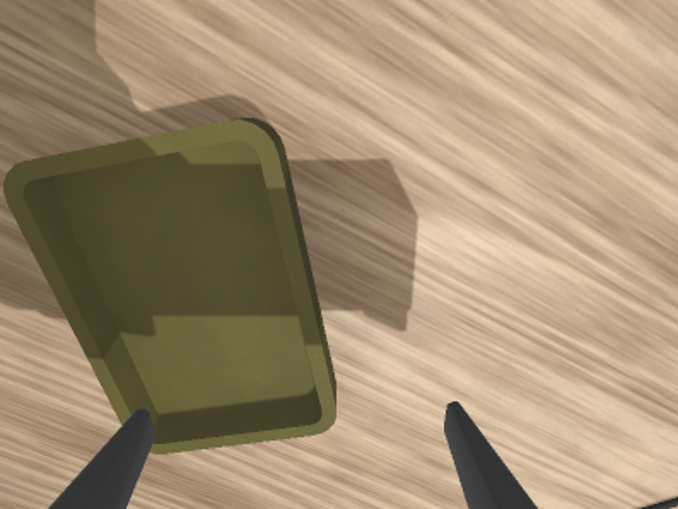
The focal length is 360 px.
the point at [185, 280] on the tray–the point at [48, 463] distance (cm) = 15.2
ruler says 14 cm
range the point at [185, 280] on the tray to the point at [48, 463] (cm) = 14
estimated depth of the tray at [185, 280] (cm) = 14.2
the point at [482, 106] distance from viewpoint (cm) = 12.1
